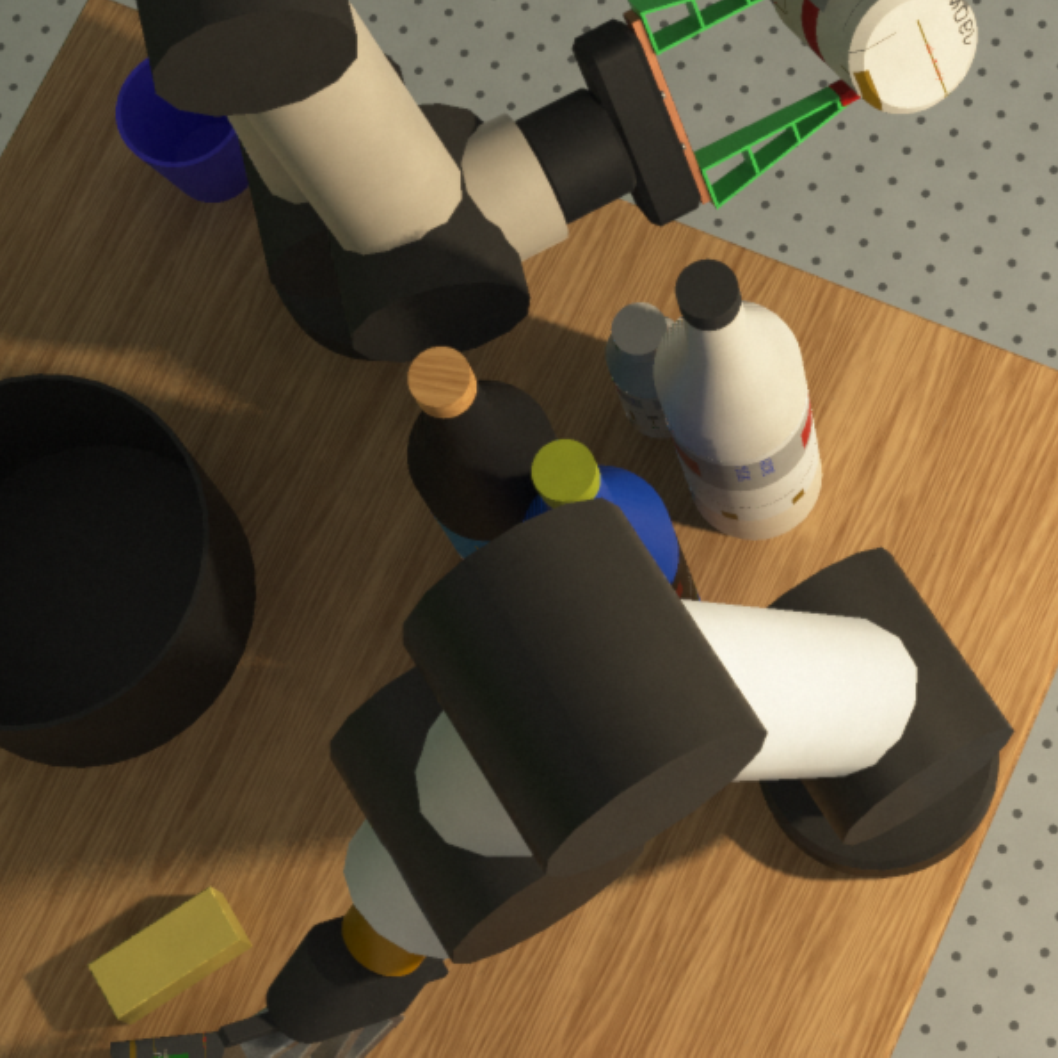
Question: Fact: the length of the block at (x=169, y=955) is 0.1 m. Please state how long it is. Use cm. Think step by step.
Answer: True span = 10.0 cm (given)
So the length is 10.0 cm.
